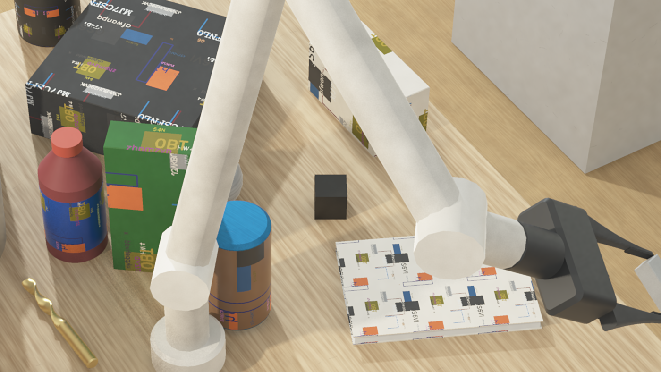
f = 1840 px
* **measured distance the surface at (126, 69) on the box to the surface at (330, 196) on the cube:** 0.27 metres
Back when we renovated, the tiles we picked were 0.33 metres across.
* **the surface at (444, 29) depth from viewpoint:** 3.58 metres
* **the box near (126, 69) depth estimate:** 1.97 metres
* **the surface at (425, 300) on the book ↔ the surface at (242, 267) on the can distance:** 0.2 metres
